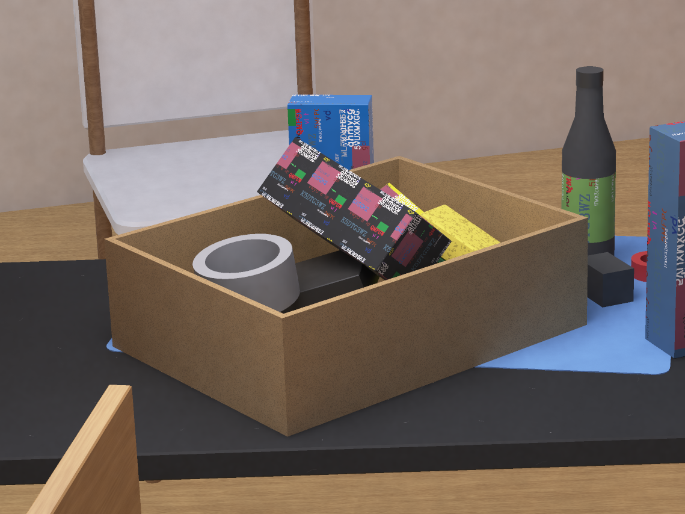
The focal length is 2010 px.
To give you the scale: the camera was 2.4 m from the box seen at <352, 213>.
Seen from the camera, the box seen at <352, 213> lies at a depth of 2.4 m.
